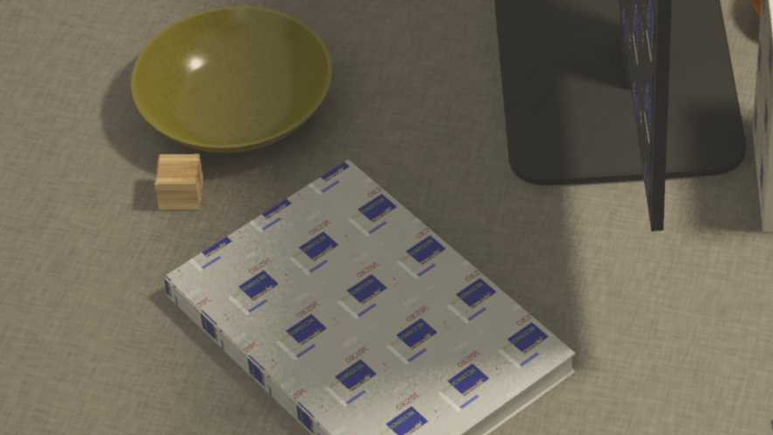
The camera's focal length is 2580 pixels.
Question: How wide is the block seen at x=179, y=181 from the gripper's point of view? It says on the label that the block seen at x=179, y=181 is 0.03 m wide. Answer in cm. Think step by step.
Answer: Physical span = 3.0 cm (as stated)
So the width is 3.0 cm.
